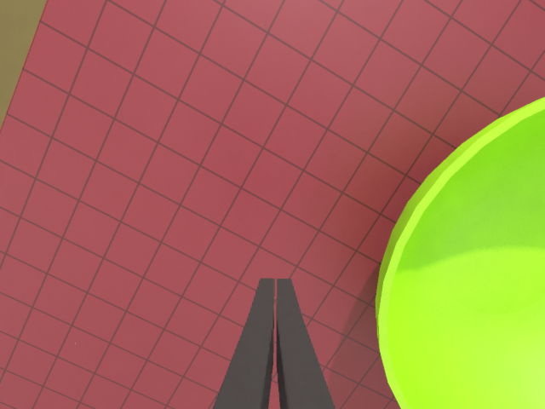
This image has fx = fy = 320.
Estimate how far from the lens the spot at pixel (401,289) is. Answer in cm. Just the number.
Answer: 14.9
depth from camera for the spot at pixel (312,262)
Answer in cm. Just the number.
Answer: 16.3
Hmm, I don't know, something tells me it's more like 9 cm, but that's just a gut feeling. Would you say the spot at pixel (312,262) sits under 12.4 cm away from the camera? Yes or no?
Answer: No
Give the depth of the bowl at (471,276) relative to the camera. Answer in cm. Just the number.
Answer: 16.1
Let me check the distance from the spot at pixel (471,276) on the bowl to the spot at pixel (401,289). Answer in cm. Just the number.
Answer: 4.2
